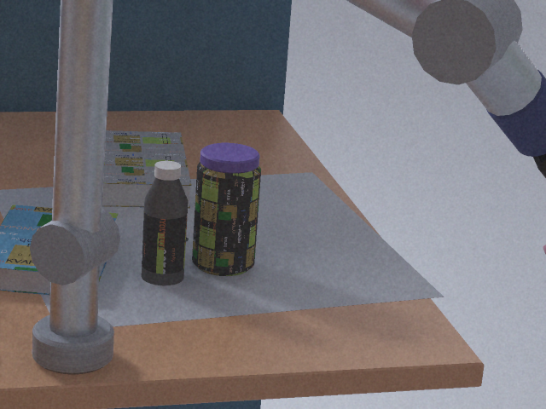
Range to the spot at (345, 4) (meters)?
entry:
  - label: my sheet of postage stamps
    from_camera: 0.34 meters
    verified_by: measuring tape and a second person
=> 6.38 meters
